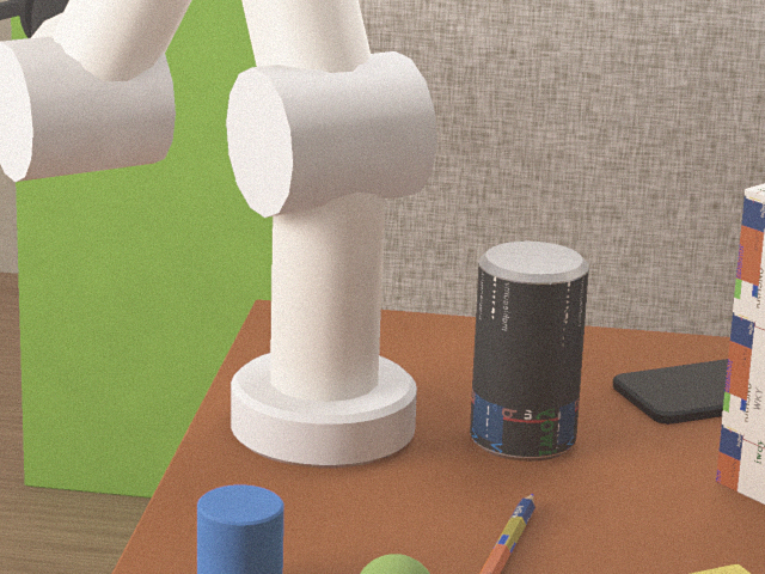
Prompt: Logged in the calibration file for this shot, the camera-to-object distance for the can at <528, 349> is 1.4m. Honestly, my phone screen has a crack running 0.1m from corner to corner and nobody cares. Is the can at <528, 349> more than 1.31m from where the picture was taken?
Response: yes

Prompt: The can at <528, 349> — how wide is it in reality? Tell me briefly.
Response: 0.07m wide.

